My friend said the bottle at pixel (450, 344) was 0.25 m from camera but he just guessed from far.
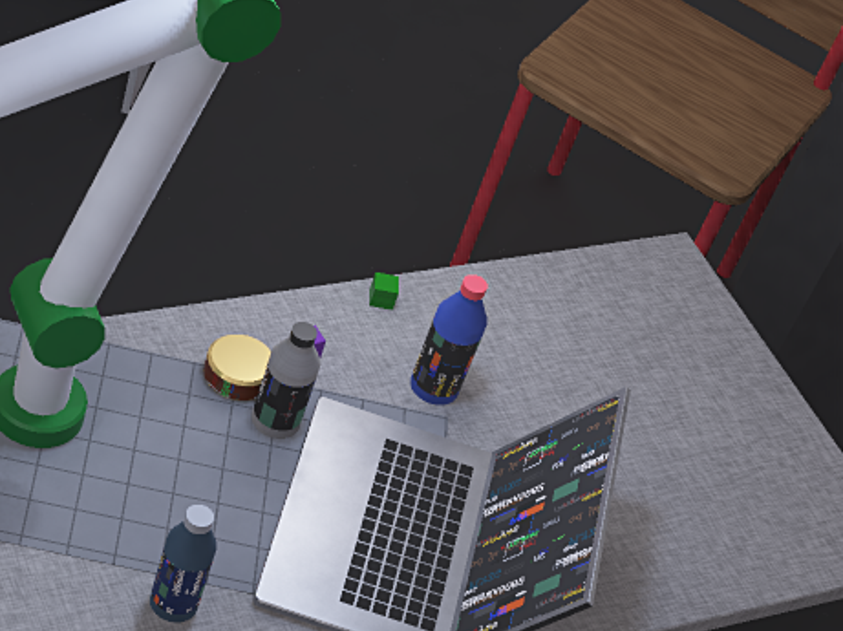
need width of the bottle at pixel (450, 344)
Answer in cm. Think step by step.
Depth ≈ 258.2 cm
Endpoints: (430, 330), (476, 348)
Size in pixels = sqrt((476 - 430)^2 + (348 - 330)^2) = 49 px
Focal length ≈ 2140 px
Real size = depth * size in pixels / focal length = 258.2 * 49 / 2140 = 5.9 cm
